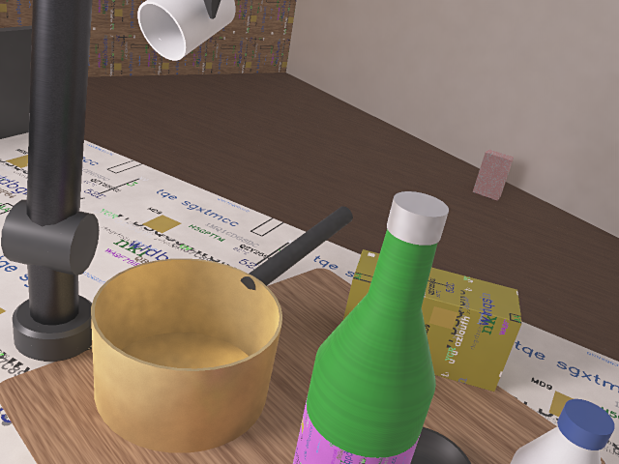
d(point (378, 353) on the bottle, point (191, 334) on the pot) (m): 0.363
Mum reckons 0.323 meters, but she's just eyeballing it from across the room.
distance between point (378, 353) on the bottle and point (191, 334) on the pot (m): 0.363
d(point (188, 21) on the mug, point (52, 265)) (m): 0.365
